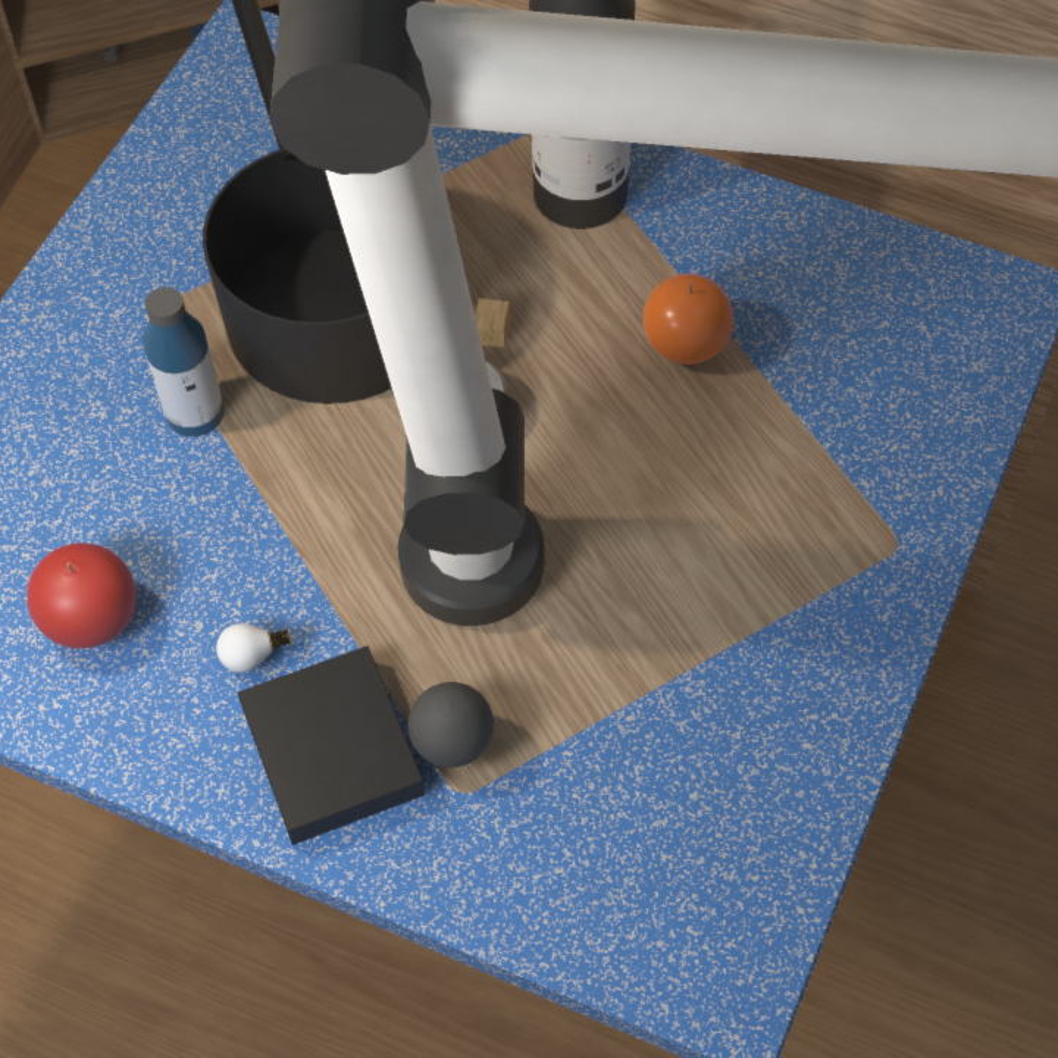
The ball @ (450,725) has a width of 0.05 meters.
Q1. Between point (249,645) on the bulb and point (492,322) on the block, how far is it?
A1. Roughly 0.3 meters

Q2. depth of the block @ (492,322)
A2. Roughly 1.37 meters

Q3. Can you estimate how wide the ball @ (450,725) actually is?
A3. 0.05 meters

